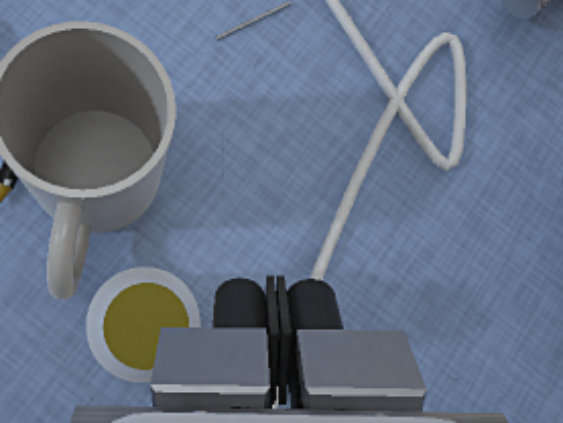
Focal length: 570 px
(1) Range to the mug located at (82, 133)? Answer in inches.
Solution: 11.7
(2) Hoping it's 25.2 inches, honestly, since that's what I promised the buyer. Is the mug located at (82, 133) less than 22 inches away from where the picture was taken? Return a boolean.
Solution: true
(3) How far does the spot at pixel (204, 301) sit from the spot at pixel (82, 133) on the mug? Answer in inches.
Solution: 4.4
